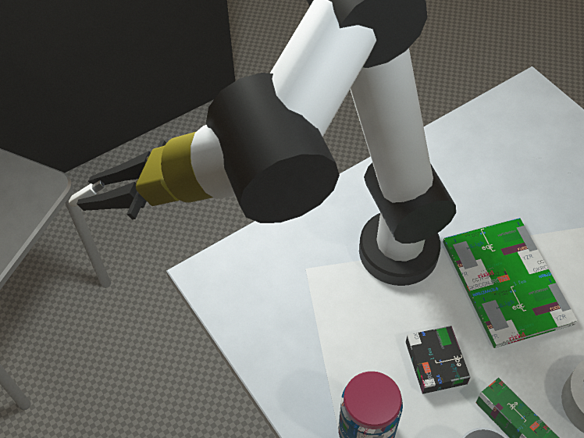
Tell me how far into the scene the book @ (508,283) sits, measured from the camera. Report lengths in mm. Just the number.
1244
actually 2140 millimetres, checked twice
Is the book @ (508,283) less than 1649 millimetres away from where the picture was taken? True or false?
false
